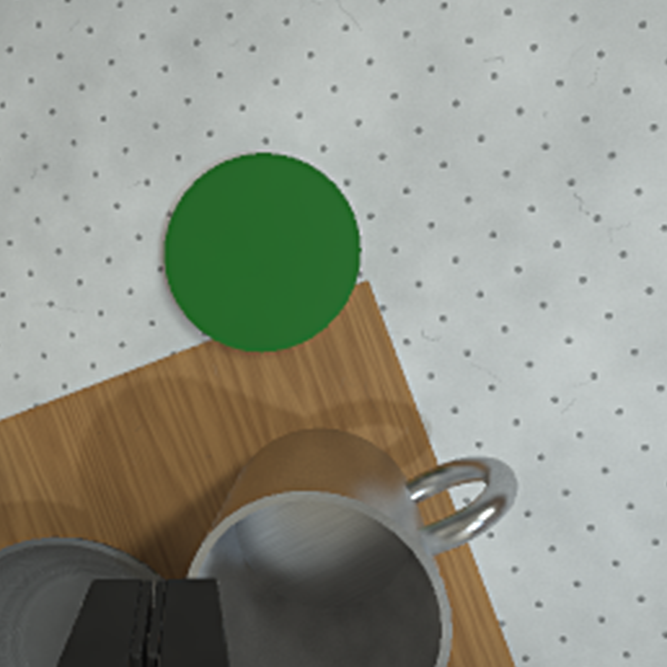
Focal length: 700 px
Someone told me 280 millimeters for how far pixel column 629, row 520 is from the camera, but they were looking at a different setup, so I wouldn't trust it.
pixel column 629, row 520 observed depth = 318 millimeters.
